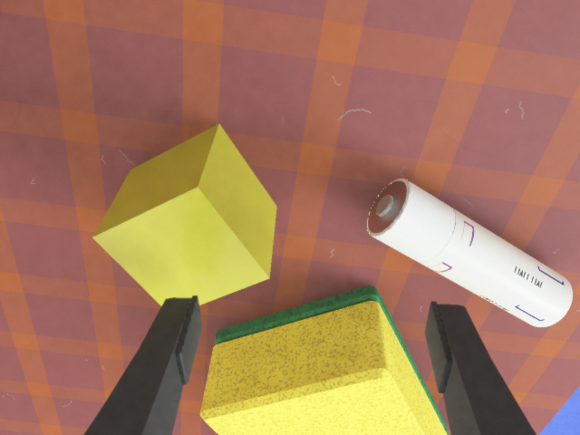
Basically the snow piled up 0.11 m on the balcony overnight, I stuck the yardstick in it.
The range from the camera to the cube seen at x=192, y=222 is 0.11 m.
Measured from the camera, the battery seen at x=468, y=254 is 0.14 m away.
